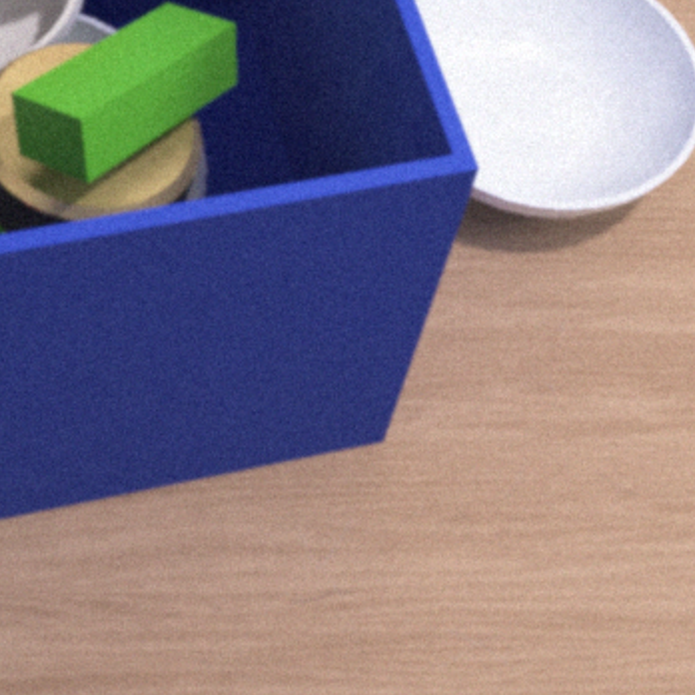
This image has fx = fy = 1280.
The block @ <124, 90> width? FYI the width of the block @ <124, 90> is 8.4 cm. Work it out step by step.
Physical size = 8.4 cm (your figure)
Answer: 8.4 cm
